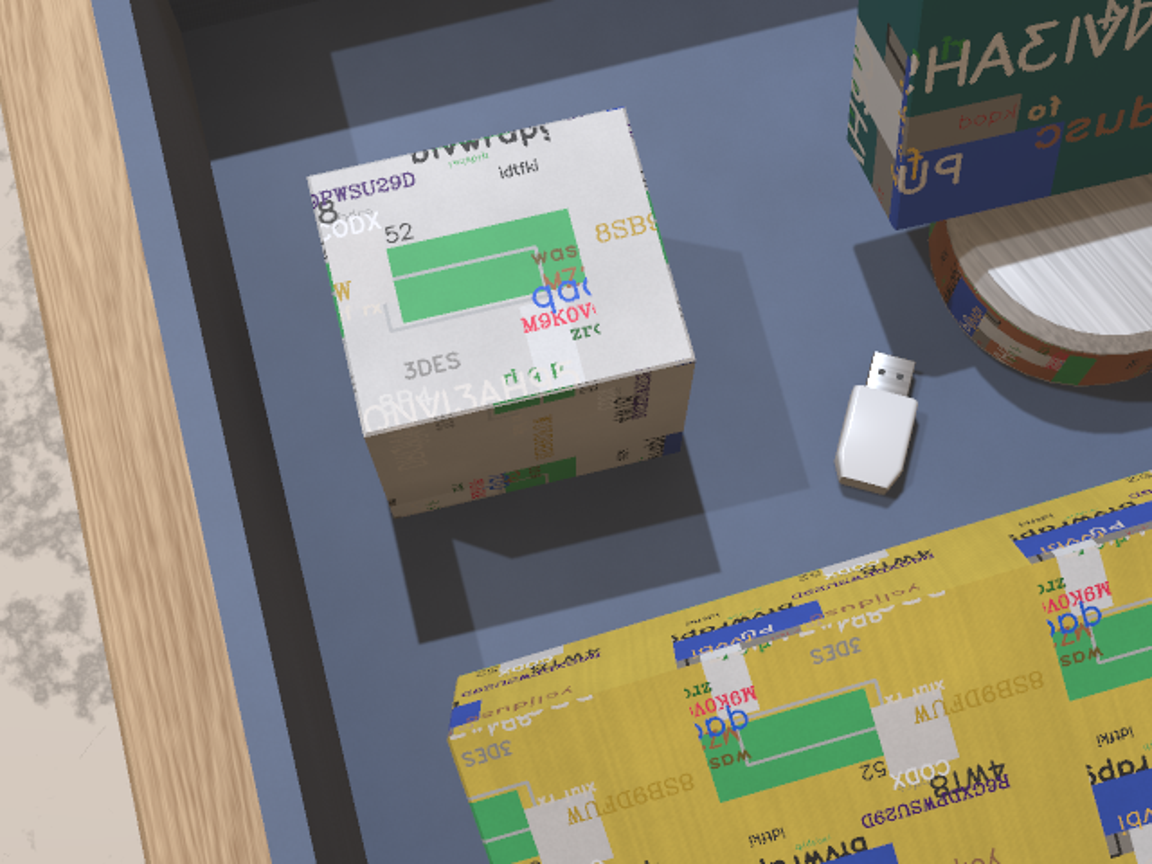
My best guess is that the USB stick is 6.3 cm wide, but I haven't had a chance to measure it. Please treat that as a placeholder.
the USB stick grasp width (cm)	1.9
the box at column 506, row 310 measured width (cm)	8.3
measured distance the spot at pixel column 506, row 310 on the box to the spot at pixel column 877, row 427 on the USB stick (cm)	12.3
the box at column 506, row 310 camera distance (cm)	46.3
